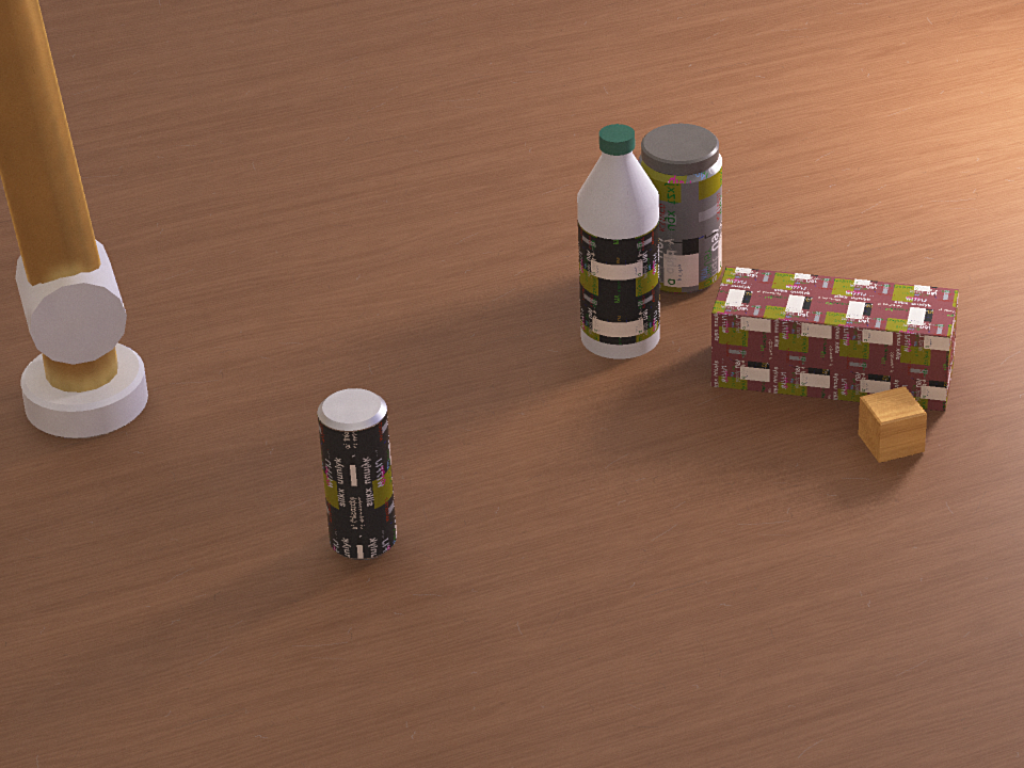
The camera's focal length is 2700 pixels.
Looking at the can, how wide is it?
5 cm
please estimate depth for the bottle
228 cm
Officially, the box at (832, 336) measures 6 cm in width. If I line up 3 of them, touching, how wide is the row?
18 cm
